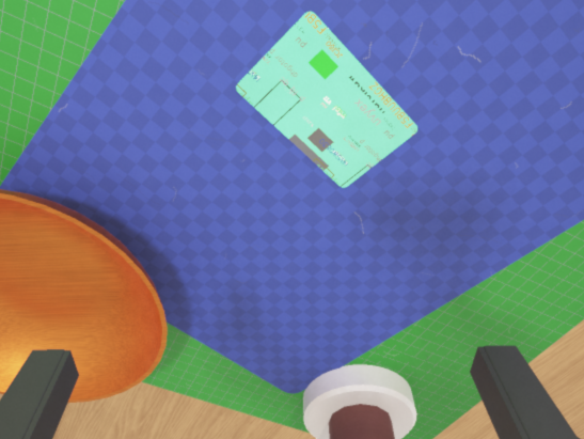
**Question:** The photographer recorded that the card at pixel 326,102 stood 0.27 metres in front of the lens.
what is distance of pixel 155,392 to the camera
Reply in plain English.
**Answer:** 1.597 metres from the camera.

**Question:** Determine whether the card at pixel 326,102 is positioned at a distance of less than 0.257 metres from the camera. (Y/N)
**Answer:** N

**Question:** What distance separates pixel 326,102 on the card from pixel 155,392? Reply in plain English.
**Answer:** I get 1.562 metres.

